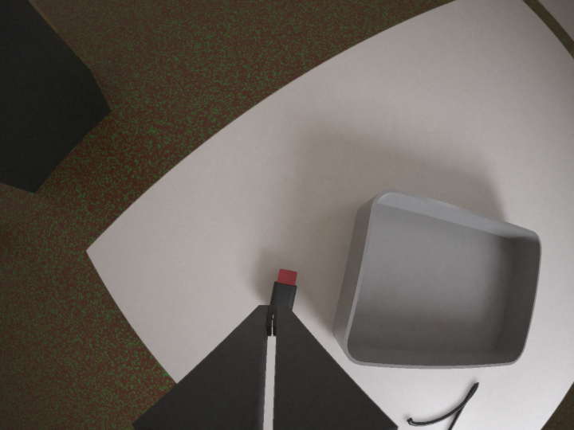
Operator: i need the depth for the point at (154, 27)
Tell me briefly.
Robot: It's roughly 48.5 inches from the lens.
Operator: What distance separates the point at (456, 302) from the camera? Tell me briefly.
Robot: It's 10.4 inches away.
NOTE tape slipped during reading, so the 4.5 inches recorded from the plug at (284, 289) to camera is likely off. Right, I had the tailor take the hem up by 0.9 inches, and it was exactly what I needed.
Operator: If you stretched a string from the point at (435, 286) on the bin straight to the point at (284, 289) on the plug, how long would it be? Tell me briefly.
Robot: That's roughly 6.8 inches.
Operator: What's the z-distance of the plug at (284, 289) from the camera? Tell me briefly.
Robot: That's 9.9 inches.
